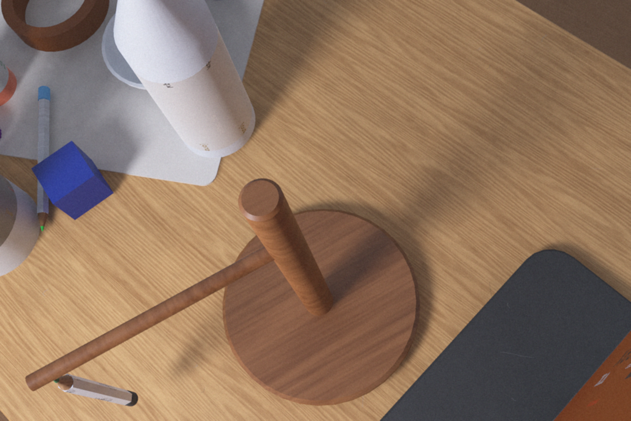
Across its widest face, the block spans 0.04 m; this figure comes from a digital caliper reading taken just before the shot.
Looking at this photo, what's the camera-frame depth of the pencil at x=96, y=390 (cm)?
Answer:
39.9cm
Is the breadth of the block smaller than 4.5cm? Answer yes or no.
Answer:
Yes
